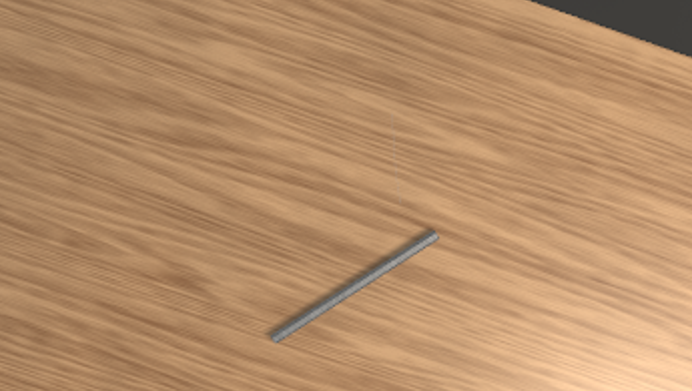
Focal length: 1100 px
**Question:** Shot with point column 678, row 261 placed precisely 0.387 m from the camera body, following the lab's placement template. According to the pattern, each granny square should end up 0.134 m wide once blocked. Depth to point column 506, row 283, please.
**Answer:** 0.386 m

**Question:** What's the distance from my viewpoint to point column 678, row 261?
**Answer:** 0.387 m

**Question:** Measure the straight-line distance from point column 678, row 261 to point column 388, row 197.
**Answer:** 0.103 m

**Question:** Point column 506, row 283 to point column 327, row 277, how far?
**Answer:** 0.062 m

